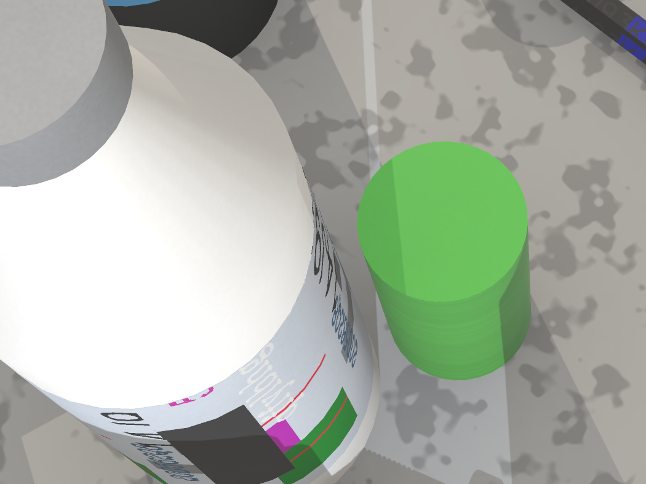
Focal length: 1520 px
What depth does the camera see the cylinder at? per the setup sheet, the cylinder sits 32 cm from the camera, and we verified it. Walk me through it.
Distance from the camera ≈ 32.0 cm, as given
Answer: 32.0 cm
